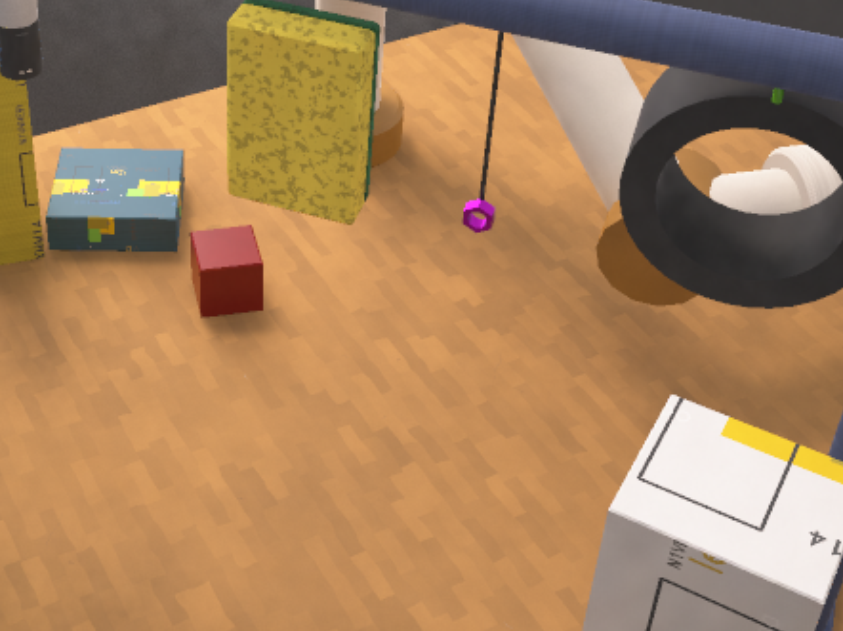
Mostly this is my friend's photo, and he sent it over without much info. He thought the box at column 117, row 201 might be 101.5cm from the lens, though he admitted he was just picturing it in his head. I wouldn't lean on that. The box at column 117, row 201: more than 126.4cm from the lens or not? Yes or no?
no
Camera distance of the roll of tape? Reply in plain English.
The camera sees the roll of tape at a depth of 63.8cm.
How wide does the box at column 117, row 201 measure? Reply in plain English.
Width-wise, the box at column 117, row 201 comes in at 8.5cm.
